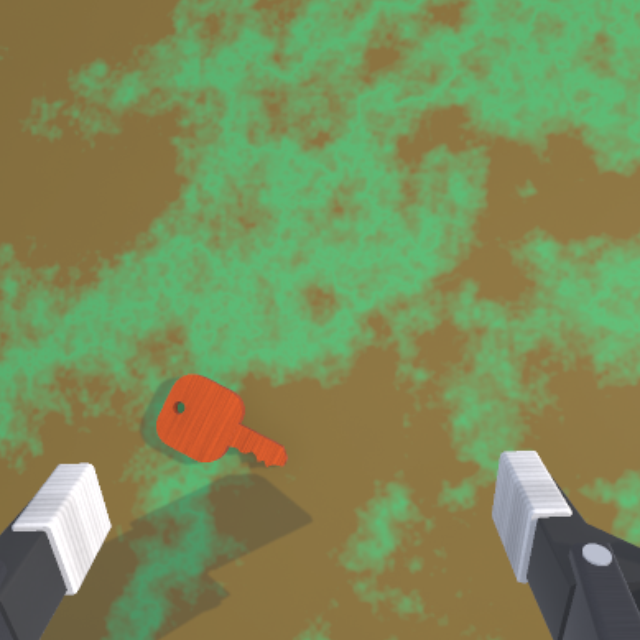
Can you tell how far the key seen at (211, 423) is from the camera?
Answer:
16.1 cm
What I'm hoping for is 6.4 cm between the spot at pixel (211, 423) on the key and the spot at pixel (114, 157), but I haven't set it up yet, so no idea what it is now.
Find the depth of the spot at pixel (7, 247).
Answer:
18.3 cm
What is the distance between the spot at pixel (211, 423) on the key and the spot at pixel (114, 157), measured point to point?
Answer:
9.5 cm
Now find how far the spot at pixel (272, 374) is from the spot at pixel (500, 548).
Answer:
8.7 cm
